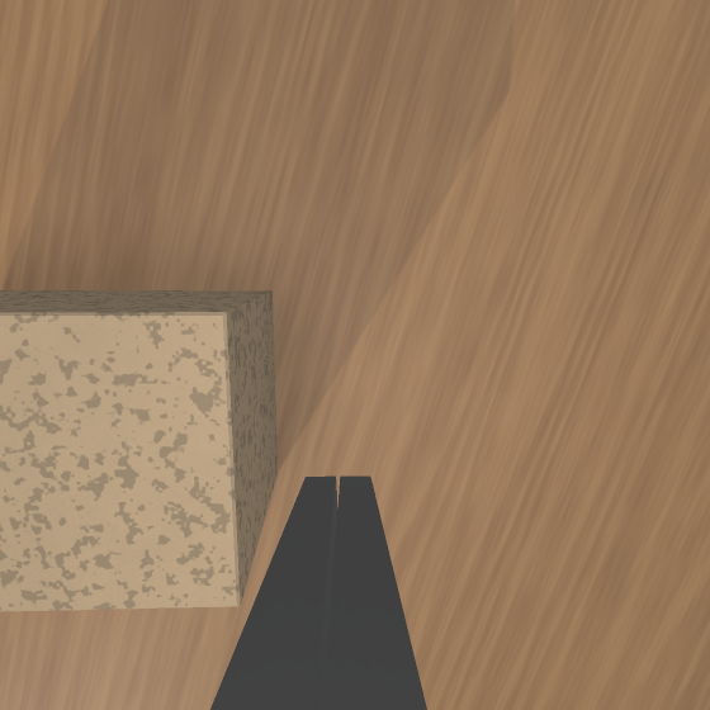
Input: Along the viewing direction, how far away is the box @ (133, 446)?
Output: About 5.2 in.
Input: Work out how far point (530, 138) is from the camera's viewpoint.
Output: About 8.2 in.
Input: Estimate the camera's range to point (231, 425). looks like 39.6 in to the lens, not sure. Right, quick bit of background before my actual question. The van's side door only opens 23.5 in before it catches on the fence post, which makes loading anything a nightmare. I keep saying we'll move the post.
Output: About 5.2 in.
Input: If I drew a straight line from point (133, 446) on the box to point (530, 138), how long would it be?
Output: About 7.6 in.
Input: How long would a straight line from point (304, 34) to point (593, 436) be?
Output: About 8.7 in.
